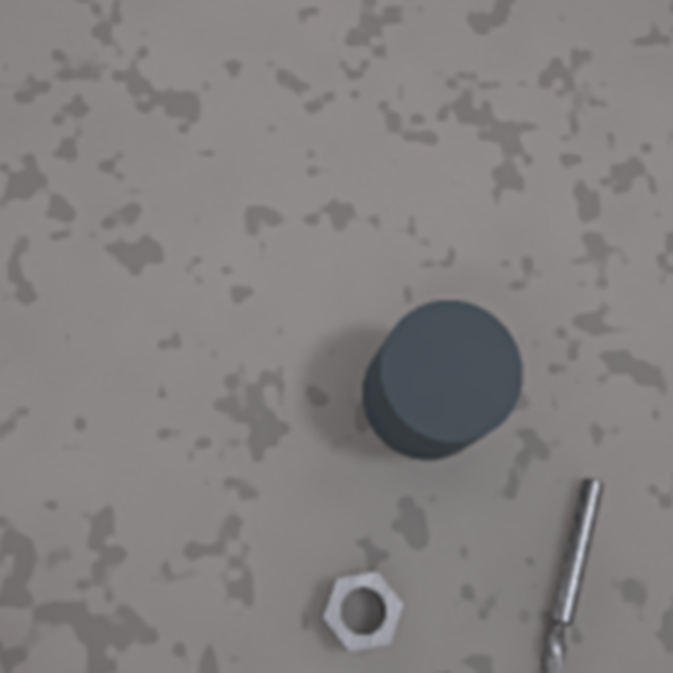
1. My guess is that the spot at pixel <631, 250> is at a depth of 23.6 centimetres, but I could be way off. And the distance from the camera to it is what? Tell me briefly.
Roughly 26.9 centimetres.
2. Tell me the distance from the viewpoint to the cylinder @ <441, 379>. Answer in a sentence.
It's about 23.1 centimetres away.
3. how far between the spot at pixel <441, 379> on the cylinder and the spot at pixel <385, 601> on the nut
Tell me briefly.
Somewhere around 4.3 centimetres.
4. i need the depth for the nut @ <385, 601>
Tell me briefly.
Looks like 24.2 centimetres.
